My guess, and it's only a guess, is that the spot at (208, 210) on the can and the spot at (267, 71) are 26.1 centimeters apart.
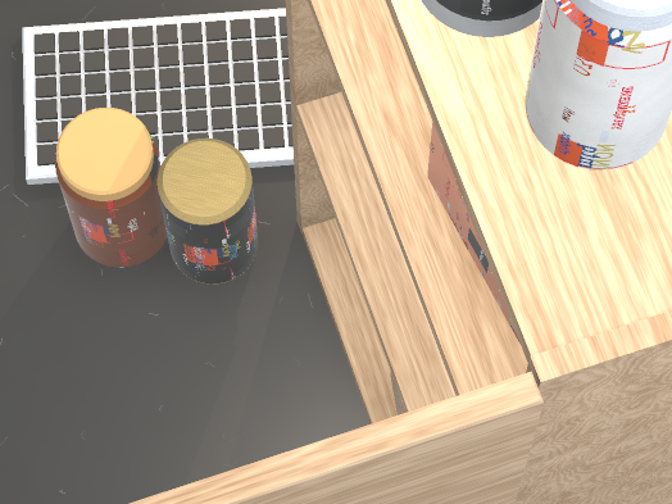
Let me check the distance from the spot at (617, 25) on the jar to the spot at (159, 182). approx. 71.8 centimeters
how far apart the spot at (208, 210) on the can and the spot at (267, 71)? approx. 19.6 centimeters
